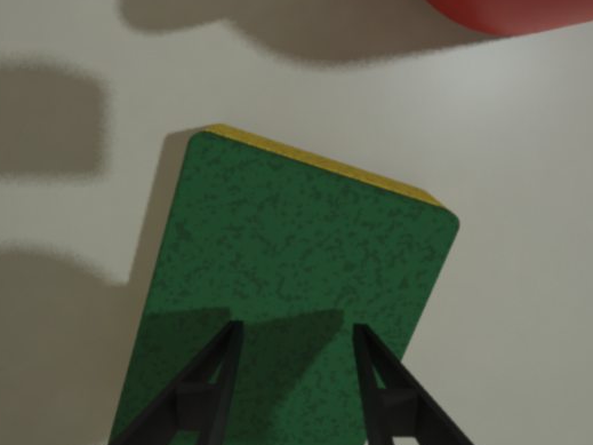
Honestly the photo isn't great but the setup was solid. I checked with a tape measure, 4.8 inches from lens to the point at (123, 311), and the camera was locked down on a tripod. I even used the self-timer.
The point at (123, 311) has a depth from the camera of 4.8 inches.
